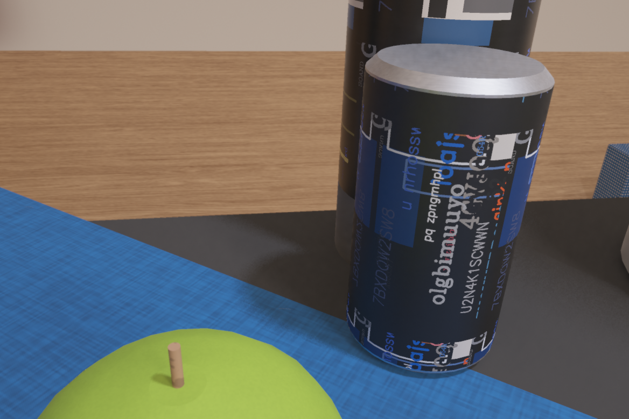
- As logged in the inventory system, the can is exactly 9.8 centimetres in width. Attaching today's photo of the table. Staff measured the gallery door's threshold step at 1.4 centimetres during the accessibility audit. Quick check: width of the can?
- 9.8 centimetres
